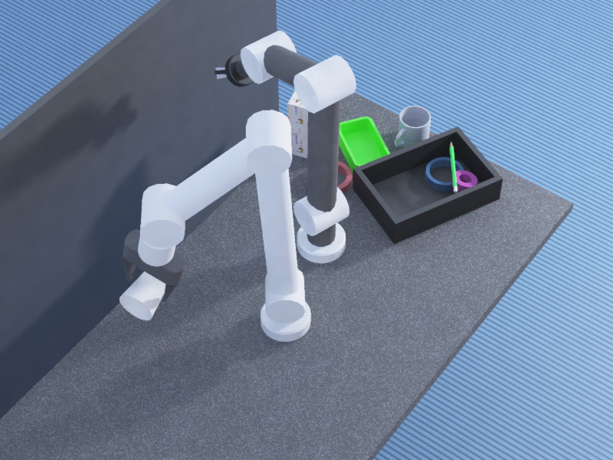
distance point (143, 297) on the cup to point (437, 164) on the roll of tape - 0.87 m
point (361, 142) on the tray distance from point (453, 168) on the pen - 0.27 m
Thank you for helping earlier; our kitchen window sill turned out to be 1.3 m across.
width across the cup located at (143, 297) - 0.07 m
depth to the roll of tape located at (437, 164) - 3.25 m
